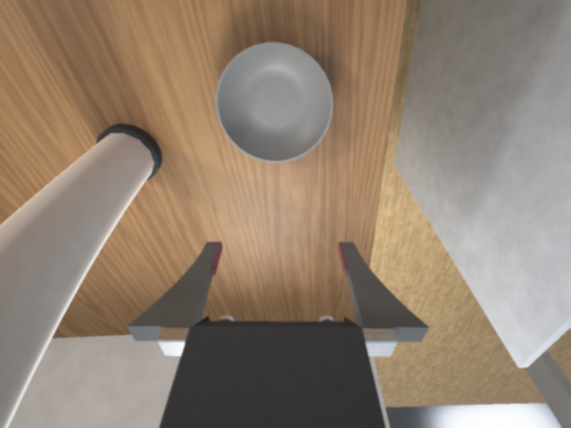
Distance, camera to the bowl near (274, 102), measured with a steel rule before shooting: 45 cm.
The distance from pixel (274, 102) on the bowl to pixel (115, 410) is 94 cm.
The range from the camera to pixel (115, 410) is 78 cm.
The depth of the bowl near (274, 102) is 45 cm.
